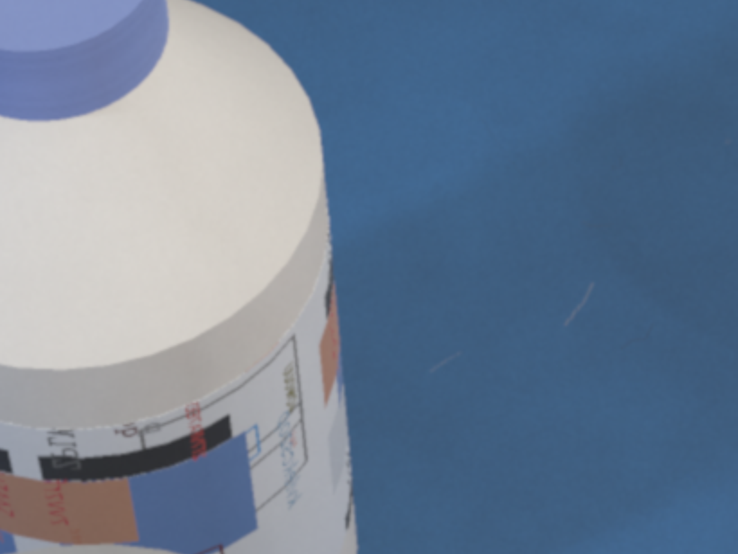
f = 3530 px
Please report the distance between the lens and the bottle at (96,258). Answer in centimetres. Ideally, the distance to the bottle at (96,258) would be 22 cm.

about 44.5 cm

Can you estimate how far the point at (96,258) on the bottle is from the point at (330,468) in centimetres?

about 7.2 cm

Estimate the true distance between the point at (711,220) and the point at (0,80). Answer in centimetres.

about 17.6 cm

